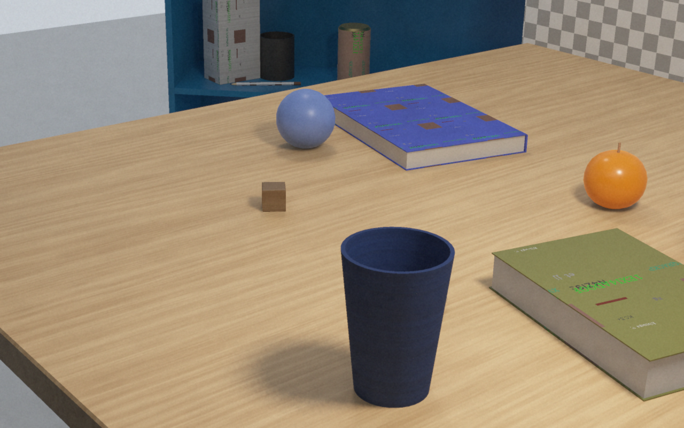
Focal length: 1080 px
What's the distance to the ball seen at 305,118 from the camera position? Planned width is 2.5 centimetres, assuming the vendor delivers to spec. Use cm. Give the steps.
Real span ≈ 6.4 cm
Endpoints: (276, 118), (334, 118)
Span in pixels = 334 - 276 = 58 px
Depth = focal length · real span / span in pixels = 1080 · 6.4 / 58 = 119.2 cm
